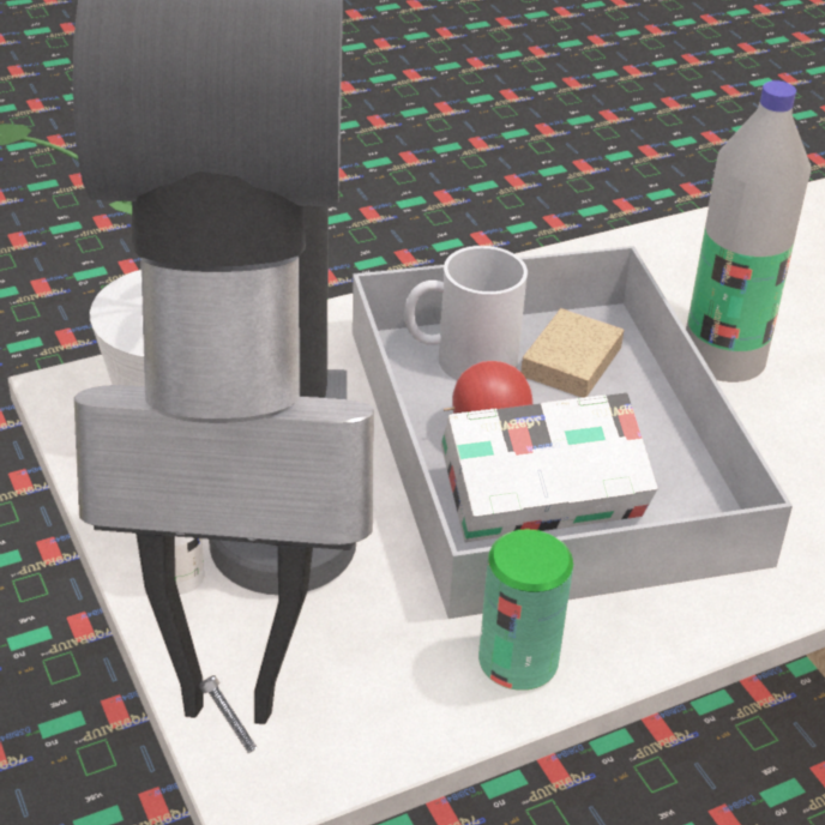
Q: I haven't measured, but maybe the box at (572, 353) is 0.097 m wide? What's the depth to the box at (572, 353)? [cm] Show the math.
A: Real span ≈ 7.7 cm
Edges: (536, 340), (608, 365)
Apparent span = sqrt((608 - 536)^2 + (365 - 340)^2) = 76 px
Focal length ≈ 1560 px
Distance = focal length * real span / apparent span = 1560 * 7.7 / 76 = 158.1 cm
